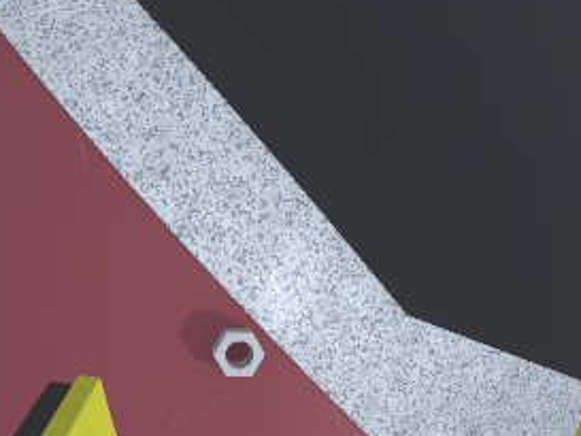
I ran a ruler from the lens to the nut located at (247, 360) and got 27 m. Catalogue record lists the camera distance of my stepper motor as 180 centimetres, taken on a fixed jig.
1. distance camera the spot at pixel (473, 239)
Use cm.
around 63 centimetres
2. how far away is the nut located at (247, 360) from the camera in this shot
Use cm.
I think there's been a mix-up: it looks like 27.4 centimetres, not 27 m.
